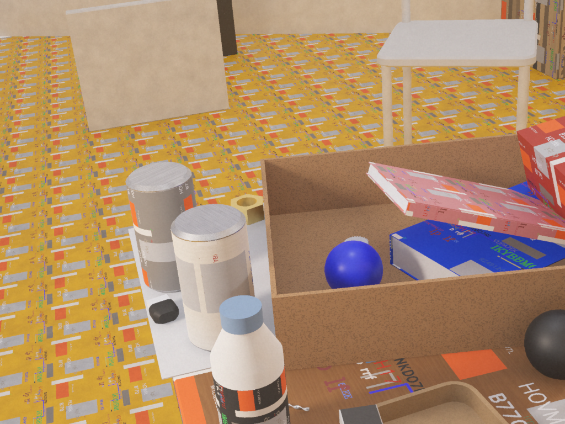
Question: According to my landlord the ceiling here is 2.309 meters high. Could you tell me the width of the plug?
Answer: For the plug, the width is 0.026 meters.

